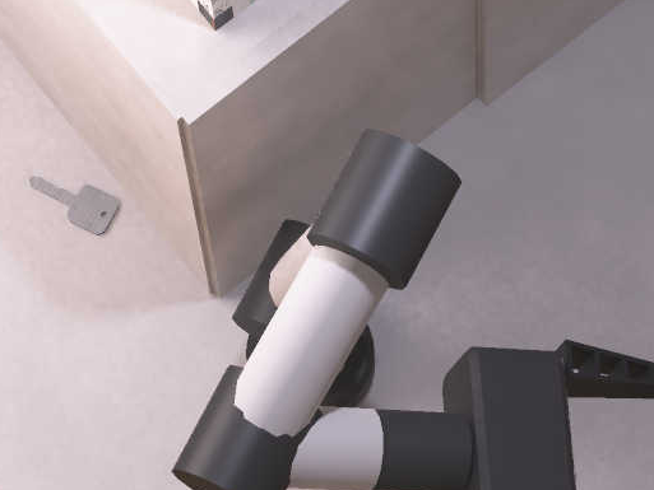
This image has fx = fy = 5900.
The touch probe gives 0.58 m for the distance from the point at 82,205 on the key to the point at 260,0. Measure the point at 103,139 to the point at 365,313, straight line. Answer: About 0.63 m
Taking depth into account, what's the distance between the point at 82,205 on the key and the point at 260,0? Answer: 0.58 m
